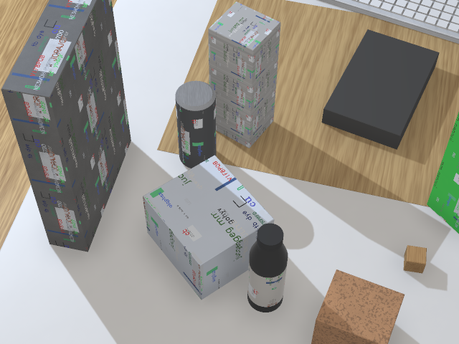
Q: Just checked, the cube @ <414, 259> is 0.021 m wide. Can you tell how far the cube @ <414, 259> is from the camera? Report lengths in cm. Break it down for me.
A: Actual size = 2.1 cm (your figure)
Opposite edges: (404, 257), (425, 260)
Size in pixels = sqrt((425 - 404)^2 + (260 - 257)^2) = 21 px
Focal length ≈ 820 px
Distance from the camera = focal length * actual size / size in pixels = 820 * 2.1 / 21 = 82.0 cm
